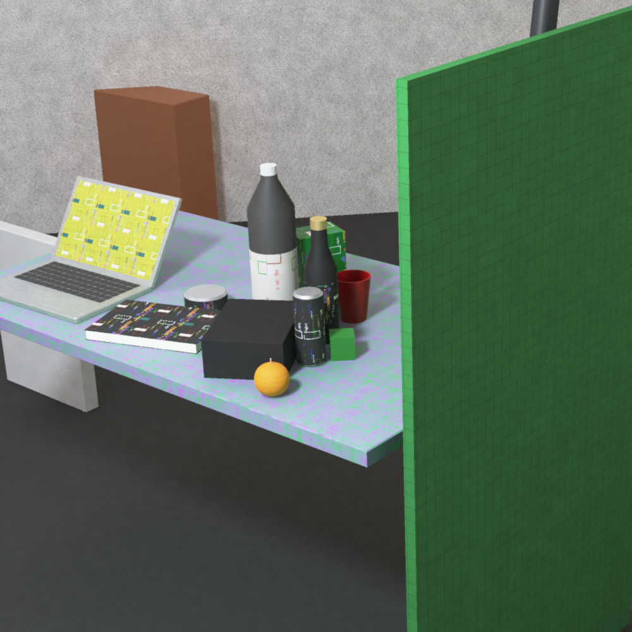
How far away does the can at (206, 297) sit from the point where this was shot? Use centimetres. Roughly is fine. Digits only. 264
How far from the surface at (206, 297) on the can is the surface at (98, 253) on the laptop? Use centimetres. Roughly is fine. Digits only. 36
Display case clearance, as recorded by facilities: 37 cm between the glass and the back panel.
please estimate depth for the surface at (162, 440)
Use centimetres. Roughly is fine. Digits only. 358
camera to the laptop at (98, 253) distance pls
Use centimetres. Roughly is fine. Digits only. 288
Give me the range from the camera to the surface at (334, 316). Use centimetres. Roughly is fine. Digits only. 248
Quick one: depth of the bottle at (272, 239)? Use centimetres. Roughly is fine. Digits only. 248
